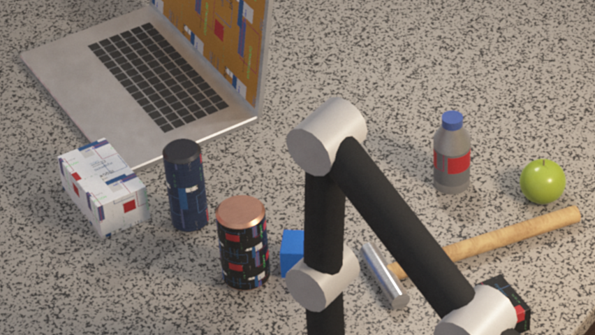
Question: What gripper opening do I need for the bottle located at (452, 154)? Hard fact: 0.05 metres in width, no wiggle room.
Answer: 0.05 metres

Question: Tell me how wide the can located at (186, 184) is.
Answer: 0.05 metres

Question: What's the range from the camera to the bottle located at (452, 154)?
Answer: 2.3 metres

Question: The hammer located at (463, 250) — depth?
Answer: 2.23 metres

